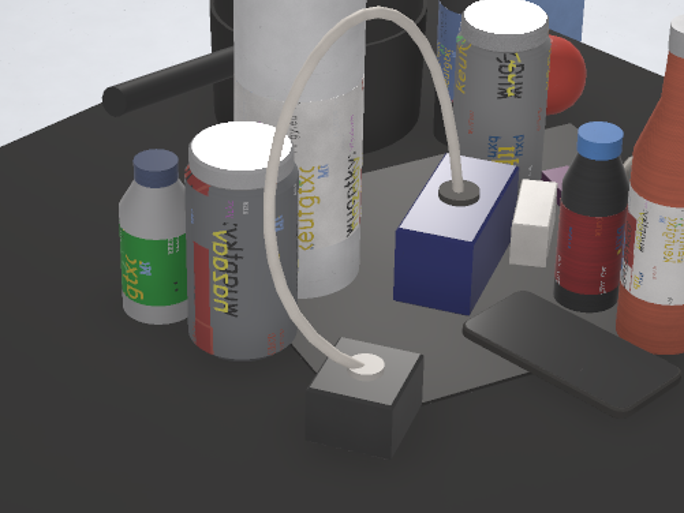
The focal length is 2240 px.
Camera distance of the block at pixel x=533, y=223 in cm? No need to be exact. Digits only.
159
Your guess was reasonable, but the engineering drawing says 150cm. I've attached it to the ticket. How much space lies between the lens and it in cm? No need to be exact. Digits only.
150
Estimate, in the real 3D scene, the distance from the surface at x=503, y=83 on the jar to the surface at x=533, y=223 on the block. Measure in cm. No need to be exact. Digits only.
10
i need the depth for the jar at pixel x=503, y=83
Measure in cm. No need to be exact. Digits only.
151
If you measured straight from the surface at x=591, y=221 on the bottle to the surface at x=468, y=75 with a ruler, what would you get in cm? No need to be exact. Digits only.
15
